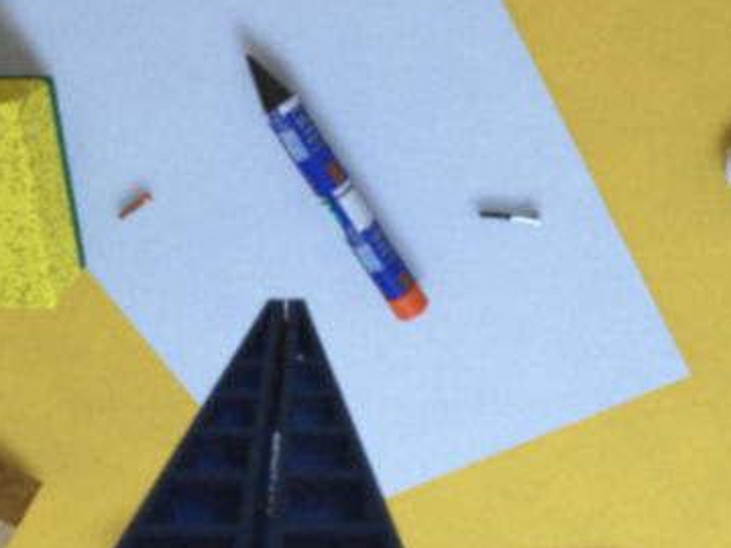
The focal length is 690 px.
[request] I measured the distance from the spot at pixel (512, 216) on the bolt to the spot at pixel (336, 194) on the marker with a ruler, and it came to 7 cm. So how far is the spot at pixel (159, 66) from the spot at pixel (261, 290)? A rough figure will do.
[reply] 10 cm
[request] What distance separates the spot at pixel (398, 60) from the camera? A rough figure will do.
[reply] 25 cm
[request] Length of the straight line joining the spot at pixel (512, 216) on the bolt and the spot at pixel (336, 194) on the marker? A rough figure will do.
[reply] 7 cm
